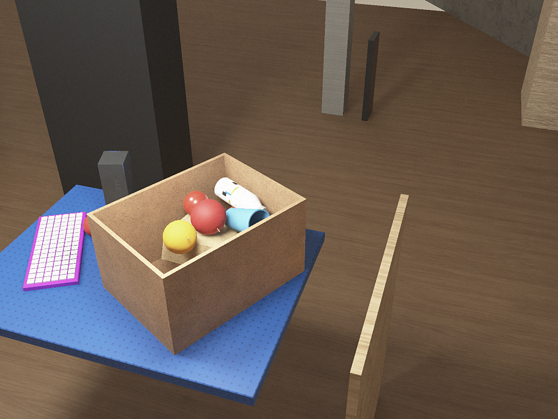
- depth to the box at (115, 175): 156 cm
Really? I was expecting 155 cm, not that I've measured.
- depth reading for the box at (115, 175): 156 cm
